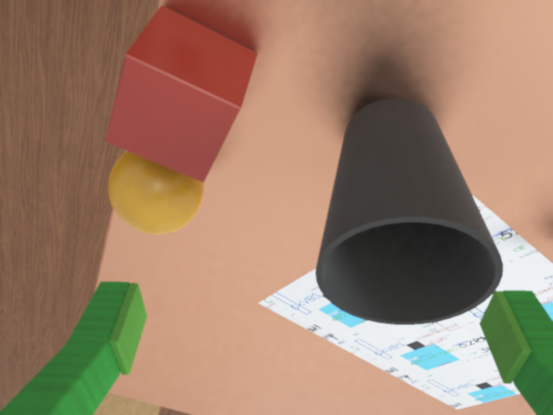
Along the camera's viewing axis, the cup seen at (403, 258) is 24.1 cm out.
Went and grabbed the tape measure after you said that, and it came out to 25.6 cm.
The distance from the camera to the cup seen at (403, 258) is 25.6 cm.
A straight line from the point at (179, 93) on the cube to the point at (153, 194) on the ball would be 7.7 cm long.
